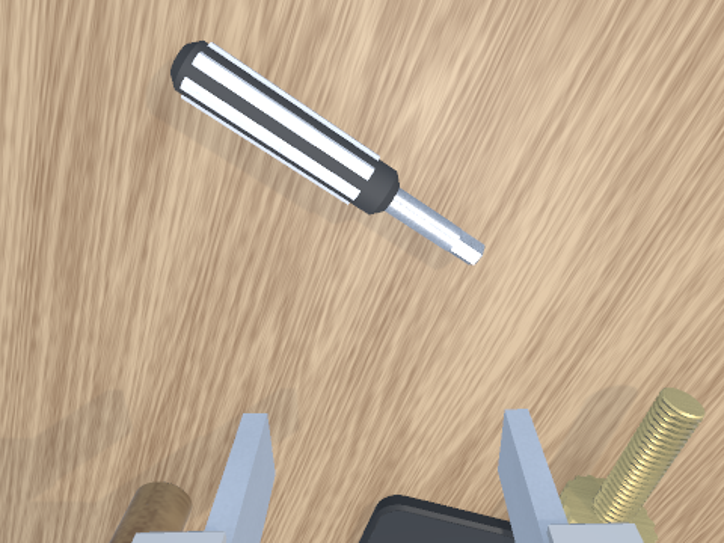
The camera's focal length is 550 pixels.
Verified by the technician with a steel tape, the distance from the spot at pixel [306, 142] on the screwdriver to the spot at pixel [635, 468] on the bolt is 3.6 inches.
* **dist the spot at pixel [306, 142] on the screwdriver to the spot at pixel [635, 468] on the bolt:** 3.6 inches.
